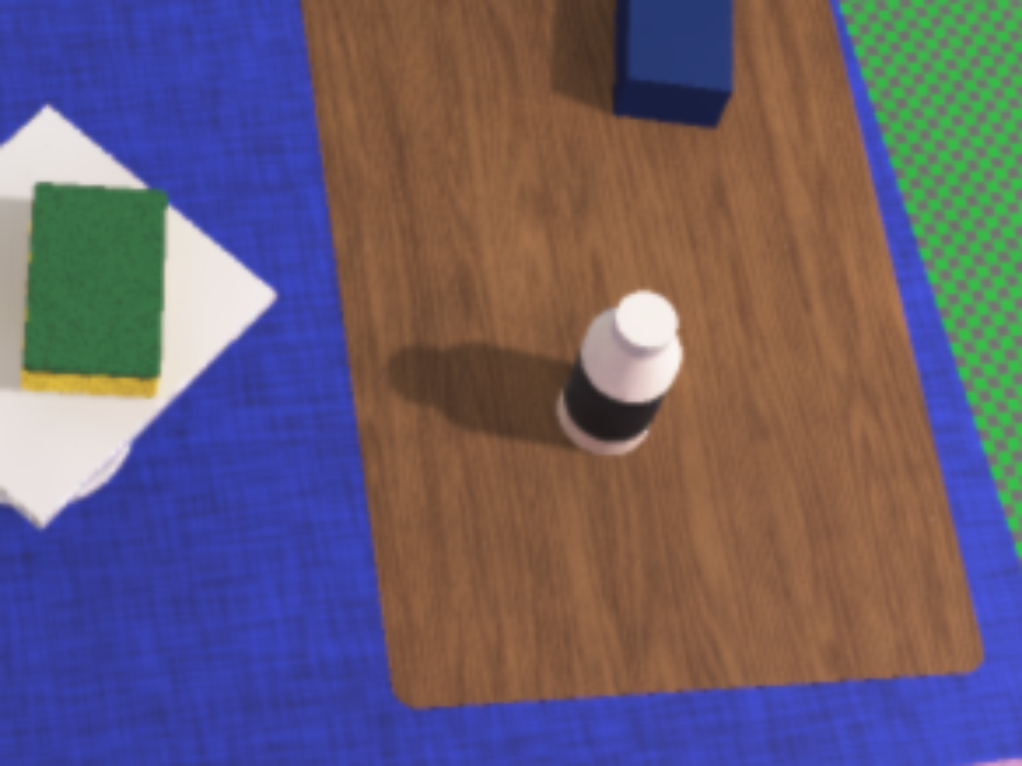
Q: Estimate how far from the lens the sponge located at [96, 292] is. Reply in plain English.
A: 4.9 feet, roughly.
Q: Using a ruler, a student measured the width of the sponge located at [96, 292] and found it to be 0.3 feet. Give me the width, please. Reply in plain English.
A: 0.3 feet
